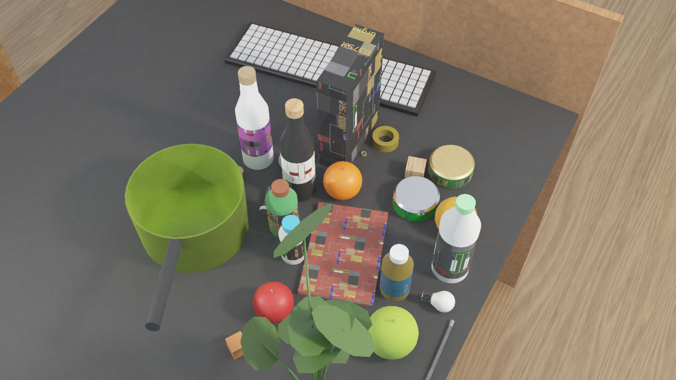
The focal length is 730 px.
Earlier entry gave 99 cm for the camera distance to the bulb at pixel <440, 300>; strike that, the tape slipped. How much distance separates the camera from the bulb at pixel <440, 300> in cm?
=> 121 cm
